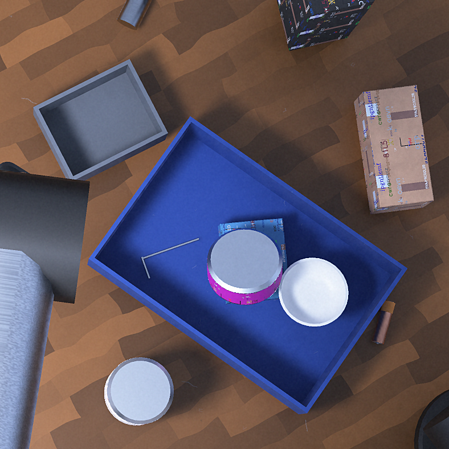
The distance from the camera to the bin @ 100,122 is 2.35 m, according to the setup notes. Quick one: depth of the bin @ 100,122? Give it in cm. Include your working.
Distance = 235.0 cm (as stated)
No estimate is needed, so the answer is 235.0 cm.
